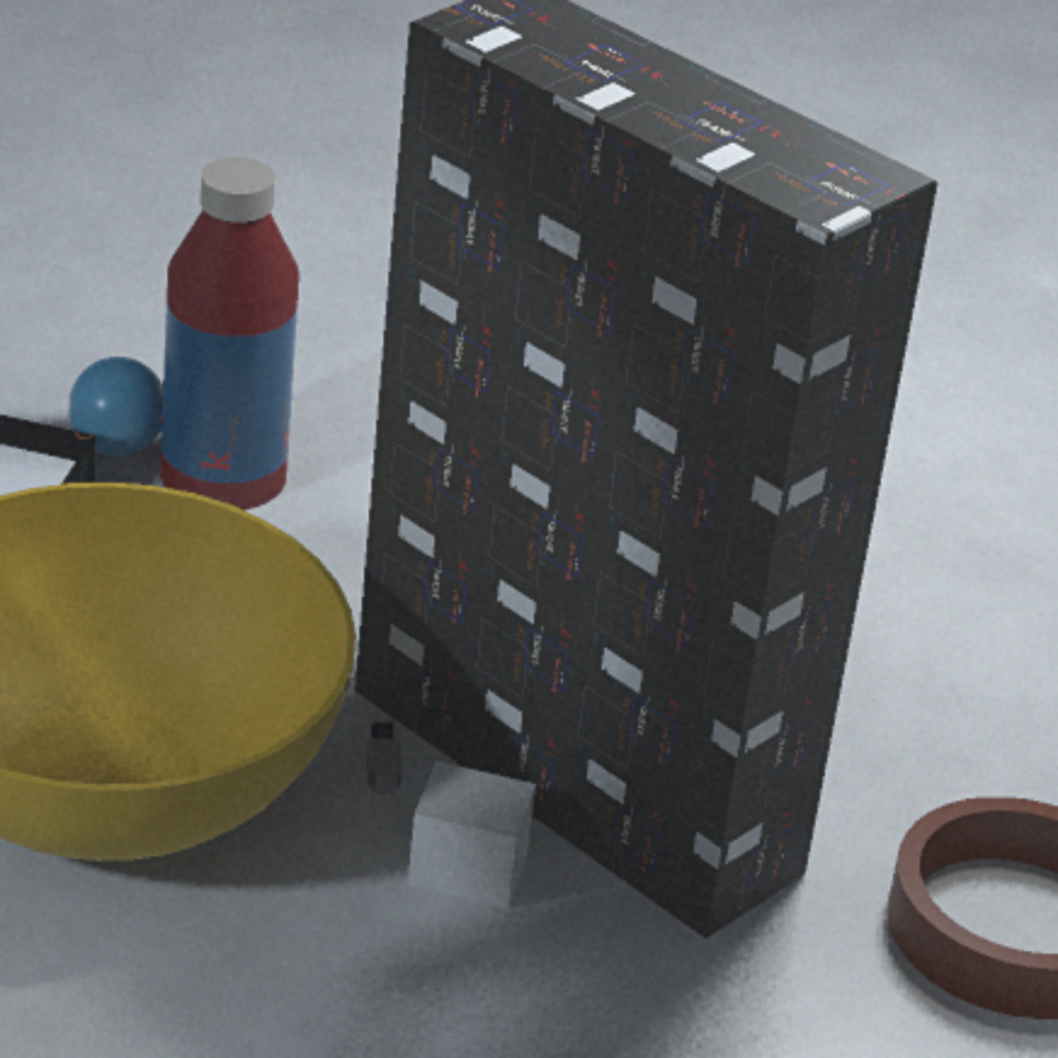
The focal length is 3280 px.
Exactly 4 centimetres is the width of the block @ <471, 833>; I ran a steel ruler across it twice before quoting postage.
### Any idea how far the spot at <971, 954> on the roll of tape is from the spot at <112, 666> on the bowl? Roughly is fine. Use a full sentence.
Measured in 3D, the distance from the spot at <971, 954> on the roll of tape to the spot at <112, 666> on the bowl is 34 centimetres.

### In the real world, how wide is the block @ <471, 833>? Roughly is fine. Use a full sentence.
The width across the block @ <471, 833> works out to 4 centimetres.

